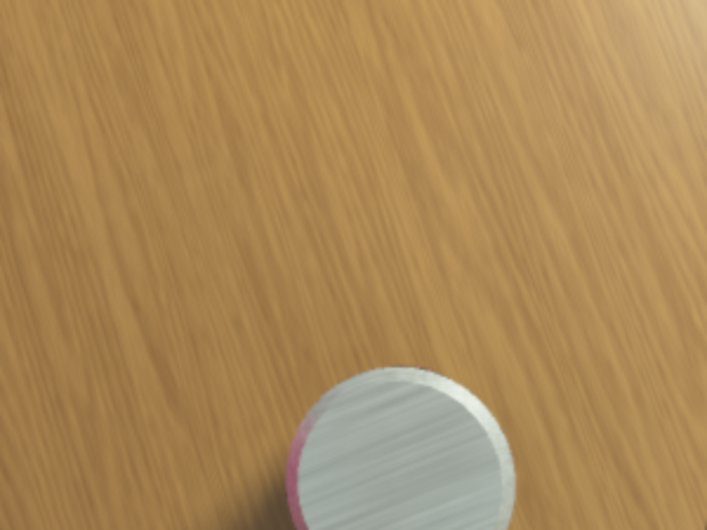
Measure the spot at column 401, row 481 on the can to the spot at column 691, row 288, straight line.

18.1 cm

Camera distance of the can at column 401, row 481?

24.3 cm

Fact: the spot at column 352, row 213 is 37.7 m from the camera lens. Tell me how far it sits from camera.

Roughly 37.7 cm. The 37.7 m figure must have the wrong number or unit.

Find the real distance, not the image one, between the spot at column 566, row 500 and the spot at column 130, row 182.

23.4 cm

